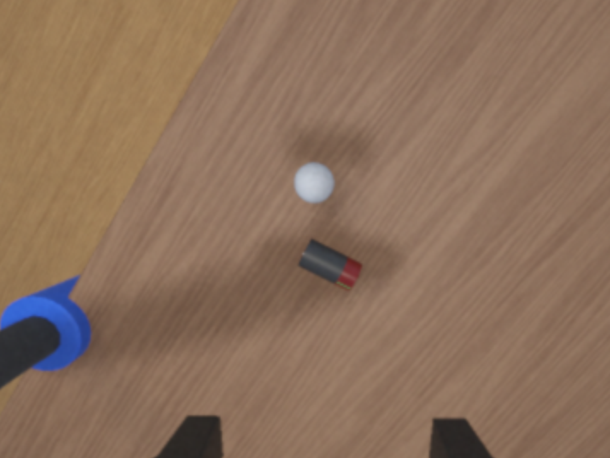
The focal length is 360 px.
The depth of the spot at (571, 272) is 374 millimetres.
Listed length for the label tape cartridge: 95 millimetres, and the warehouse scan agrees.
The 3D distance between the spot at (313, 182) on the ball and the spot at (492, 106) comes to 199 millimetres.
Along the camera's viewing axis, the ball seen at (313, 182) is 346 millimetres out.
